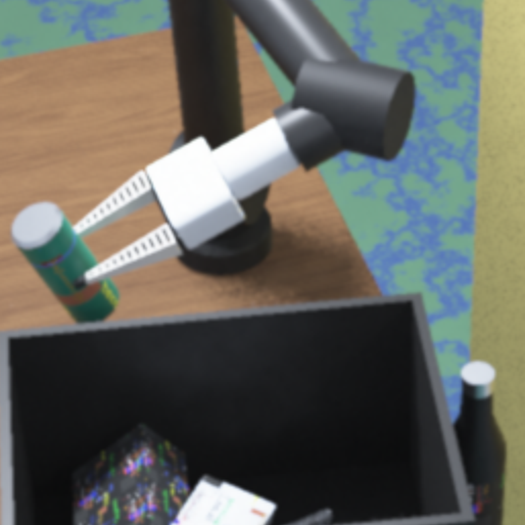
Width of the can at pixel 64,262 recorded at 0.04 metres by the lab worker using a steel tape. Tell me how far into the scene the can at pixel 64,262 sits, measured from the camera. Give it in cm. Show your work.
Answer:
Actual size ≈ 4.0 cm, as given
Endpoints: (44, 280), (86, 248)
Apparent size = √((86 − 44)² + (280 − 248)²) = 53 px
Focal length ≈ 2170 px
Depth = focal length × actual size ÷ apparent size = 2170 × 4.0 ÷ 53 = 163.8 cm
